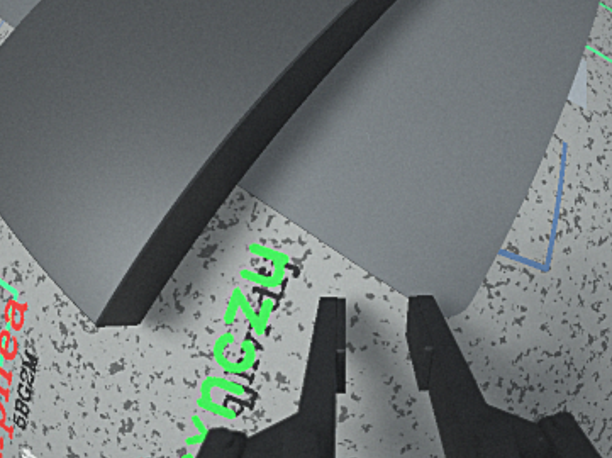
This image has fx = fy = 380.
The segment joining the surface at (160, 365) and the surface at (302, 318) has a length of 6 centimetres.
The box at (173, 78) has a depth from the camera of 12 centimetres.
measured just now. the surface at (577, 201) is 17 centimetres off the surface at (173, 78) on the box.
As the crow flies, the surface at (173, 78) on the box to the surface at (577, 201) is 17 centimetres.
